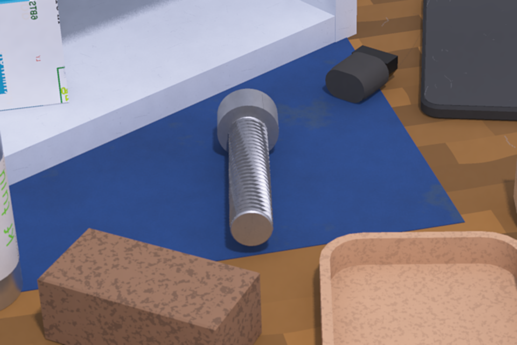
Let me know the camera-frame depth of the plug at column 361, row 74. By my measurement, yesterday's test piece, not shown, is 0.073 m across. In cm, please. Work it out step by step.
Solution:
Real size: about 2.5 cm
Opposite edges: (349, 56), (376, 90)
Size in pixels = sqrt((376 - 349)^2 + (90 - 56)^2) = 43 px
Focal length: about 1350 px
Distance = focal length * real size / size in pixels = 1350 * 2.5 / 43 = 78.5 cm
